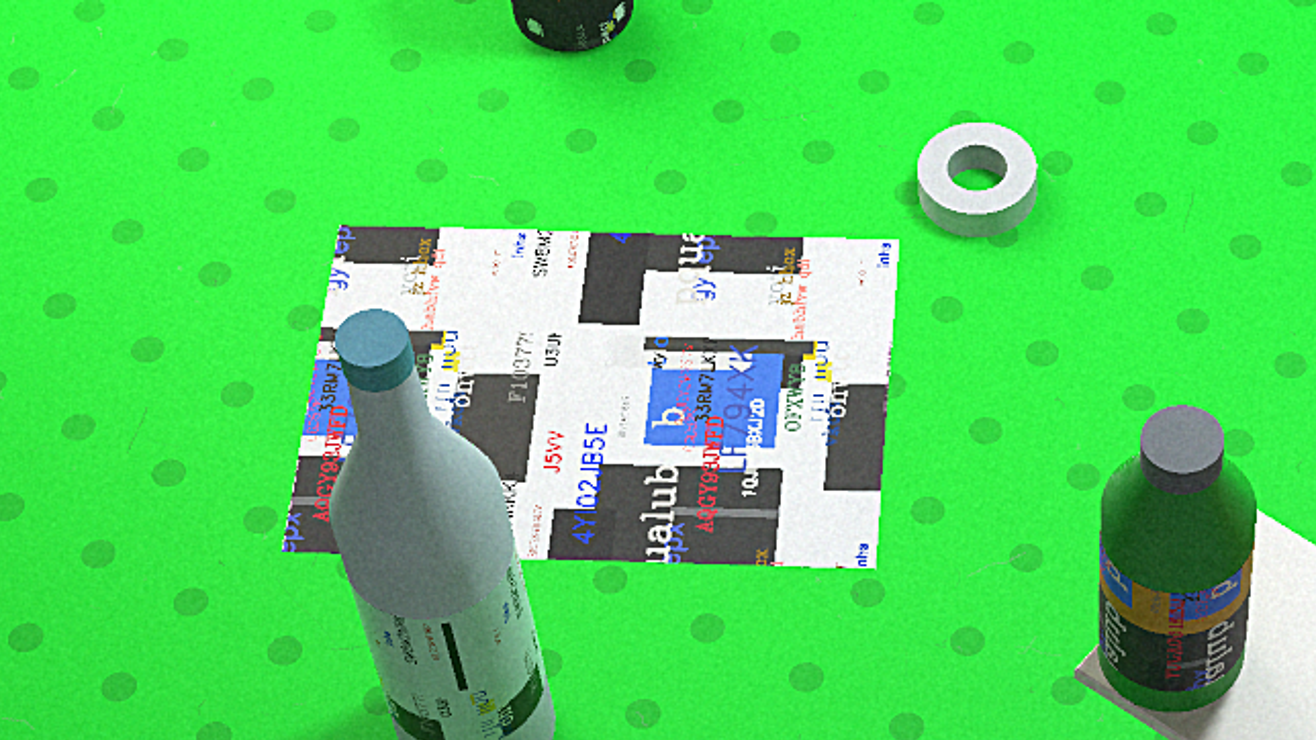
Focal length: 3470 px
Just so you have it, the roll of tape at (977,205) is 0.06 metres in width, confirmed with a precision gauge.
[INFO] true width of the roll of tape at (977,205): 0.06 metres
